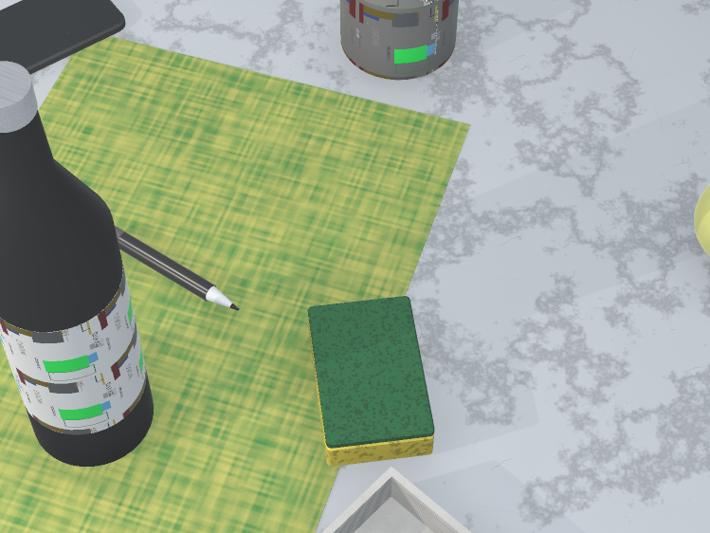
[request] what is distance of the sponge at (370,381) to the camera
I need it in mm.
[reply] 905 millimeters
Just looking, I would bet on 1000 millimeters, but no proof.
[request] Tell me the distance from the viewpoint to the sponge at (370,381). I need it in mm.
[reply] 905 millimeters
